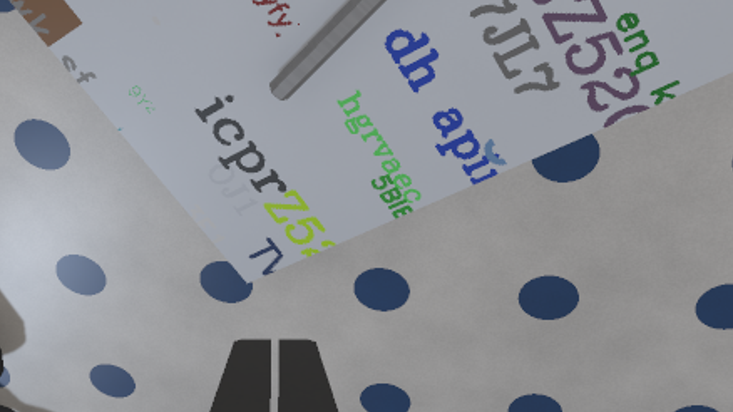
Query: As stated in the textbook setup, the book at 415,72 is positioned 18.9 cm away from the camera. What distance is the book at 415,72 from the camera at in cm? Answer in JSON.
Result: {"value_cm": 18.9}
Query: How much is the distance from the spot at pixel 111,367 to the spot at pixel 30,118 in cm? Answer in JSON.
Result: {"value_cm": 9.9}
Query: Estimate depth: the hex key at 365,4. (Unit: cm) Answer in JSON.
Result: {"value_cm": 17.6}
